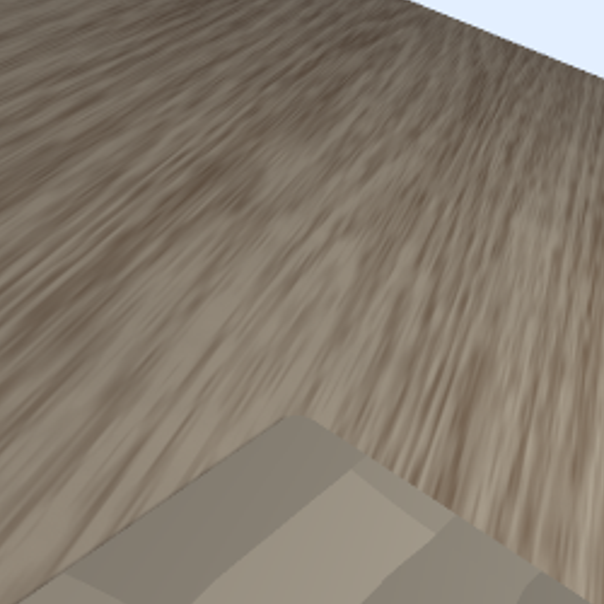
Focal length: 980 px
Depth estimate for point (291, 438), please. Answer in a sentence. Point (291, 438) sits 35.2 centimetres from the camera.
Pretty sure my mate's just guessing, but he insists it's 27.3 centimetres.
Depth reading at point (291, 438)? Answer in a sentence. Measured from the camera, point (291, 438) is 35.2 centimetres away.
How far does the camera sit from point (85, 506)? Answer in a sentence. Point (85, 506) is at a depth of 29.3 centimetres.
